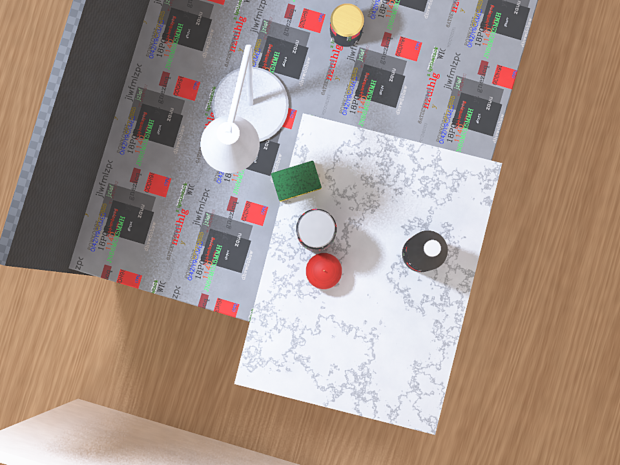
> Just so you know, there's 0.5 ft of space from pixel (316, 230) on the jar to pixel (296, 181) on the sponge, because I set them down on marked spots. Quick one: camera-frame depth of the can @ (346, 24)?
8.9 ft
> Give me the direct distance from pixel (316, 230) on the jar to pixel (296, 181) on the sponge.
0.5 ft
